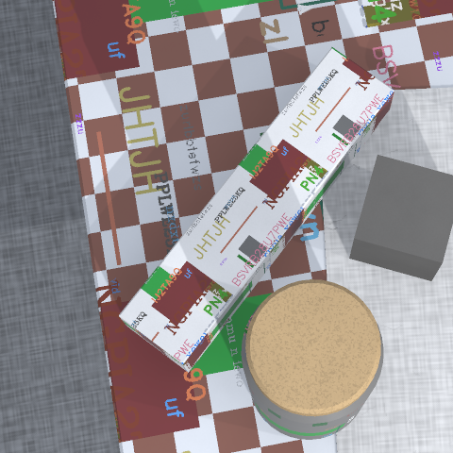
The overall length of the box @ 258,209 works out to 8 inches.
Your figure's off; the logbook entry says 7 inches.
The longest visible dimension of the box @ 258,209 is 7 inches.
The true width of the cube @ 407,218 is 2 inches.
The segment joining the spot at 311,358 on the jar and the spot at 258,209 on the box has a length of 5 inches.
